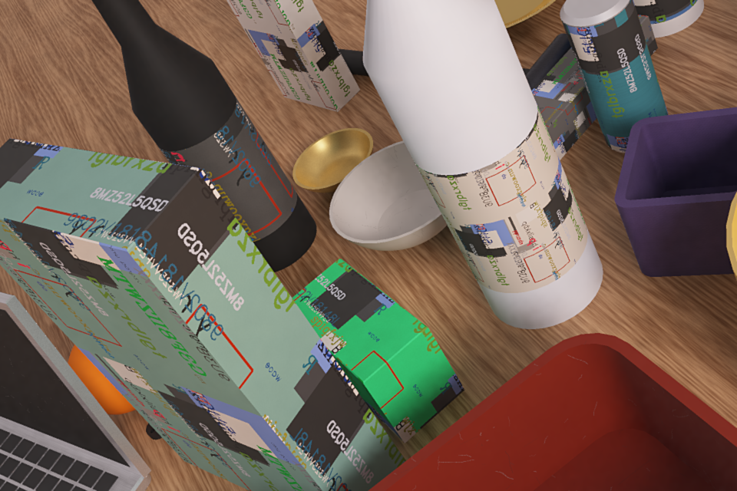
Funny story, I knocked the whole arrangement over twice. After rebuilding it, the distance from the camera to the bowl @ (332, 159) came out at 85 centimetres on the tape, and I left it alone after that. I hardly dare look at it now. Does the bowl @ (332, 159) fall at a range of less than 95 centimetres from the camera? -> Yes.
